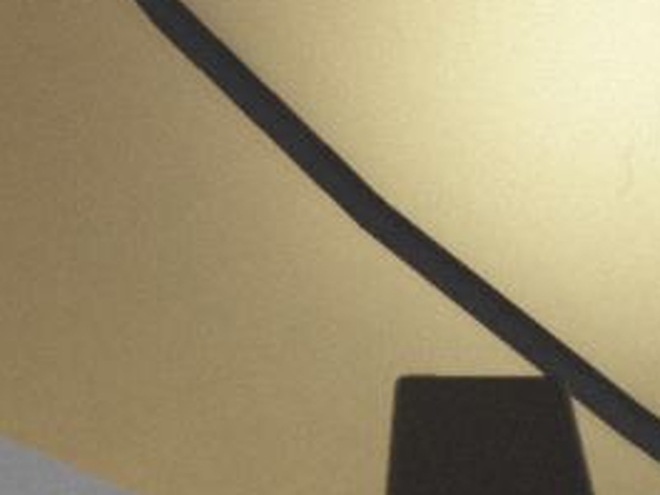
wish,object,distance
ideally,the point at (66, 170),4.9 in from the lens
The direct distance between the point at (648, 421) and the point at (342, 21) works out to 2.4 in.
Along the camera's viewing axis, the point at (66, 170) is 7.4 in out.
